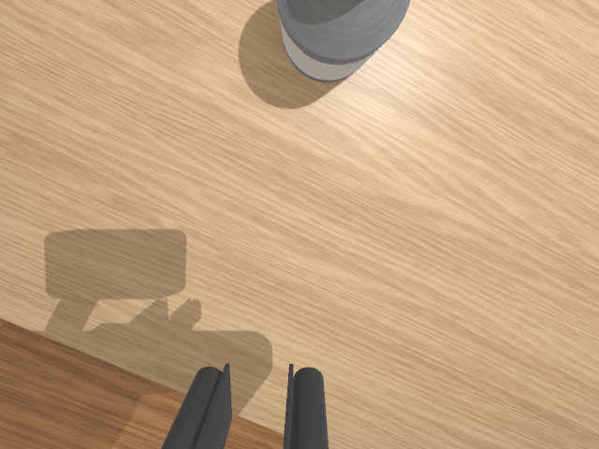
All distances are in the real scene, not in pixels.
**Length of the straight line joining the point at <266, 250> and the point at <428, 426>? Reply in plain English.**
The distance from the point at <266, 250> to the point at <428, 426> is 233 mm.

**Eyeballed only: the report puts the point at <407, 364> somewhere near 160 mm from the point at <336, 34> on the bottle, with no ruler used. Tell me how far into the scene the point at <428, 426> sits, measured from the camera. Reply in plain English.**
The point at <428, 426> has a depth from the camera of 354 mm.

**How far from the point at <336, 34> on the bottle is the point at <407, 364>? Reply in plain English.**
The 3D distance between the point at <336, 34> on the bottle and the point at <407, 364> comes to 284 mm.

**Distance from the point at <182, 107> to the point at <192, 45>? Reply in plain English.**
The point at <192, 45> and the point at <182, 107> are 44 mm apart.

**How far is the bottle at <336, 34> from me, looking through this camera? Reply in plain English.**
The depth of the bottle at <336, 34> is 169 mm.

